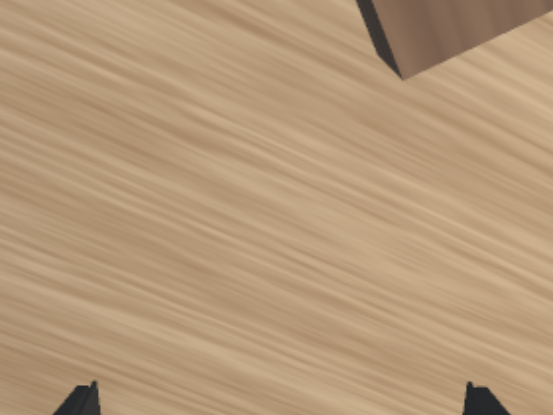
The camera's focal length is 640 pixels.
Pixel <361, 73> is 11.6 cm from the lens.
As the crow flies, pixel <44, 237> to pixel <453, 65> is 8.5 cm.
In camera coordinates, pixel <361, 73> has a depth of 11.6 cm.
